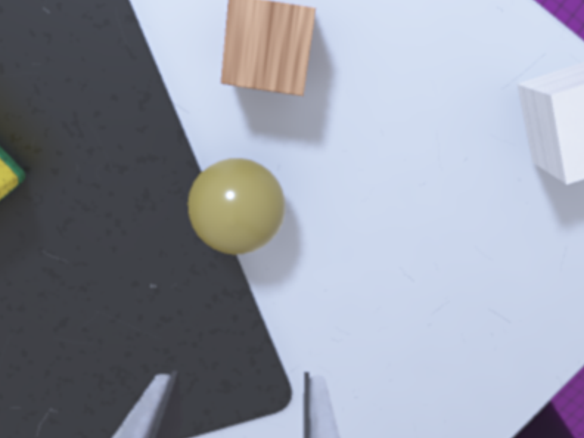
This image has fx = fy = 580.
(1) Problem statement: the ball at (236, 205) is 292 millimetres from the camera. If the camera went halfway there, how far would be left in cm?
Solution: That would be 14.6cm.
